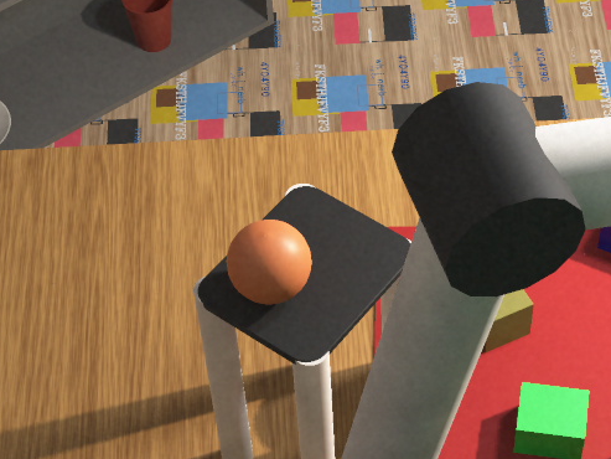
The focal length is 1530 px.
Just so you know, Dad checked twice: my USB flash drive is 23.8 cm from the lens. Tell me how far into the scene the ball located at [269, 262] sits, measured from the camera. 117 cm
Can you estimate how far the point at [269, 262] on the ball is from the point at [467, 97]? 36.6 cm
